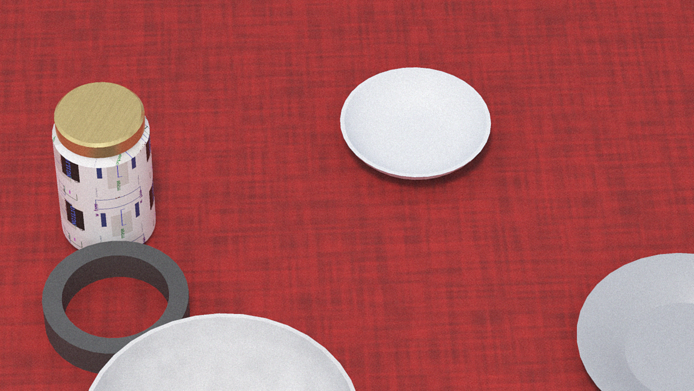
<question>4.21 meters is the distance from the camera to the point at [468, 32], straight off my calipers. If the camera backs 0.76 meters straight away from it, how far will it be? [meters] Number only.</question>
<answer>4.97</answer>
